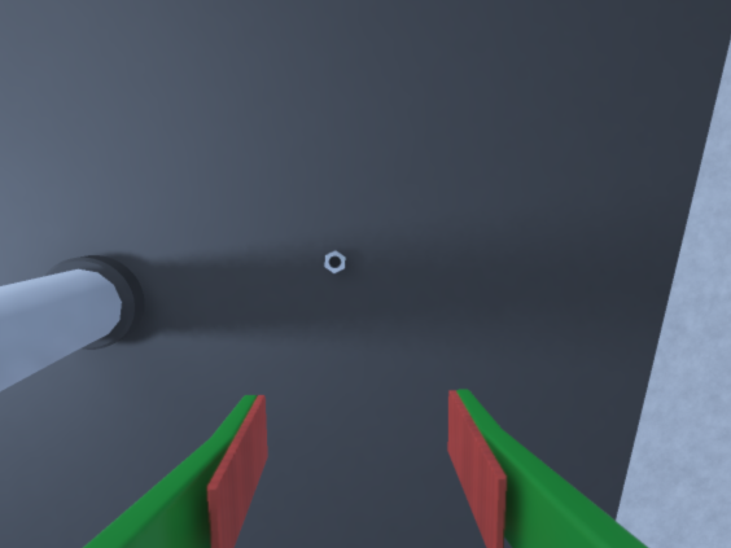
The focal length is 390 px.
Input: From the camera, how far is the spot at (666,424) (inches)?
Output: 57.6
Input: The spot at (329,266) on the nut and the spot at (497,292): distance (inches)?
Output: 6.8
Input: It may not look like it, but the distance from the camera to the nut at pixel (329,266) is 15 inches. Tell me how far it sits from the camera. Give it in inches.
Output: 15
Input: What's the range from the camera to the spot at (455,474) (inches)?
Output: 17.1
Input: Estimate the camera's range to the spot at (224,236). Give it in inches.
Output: 15.1
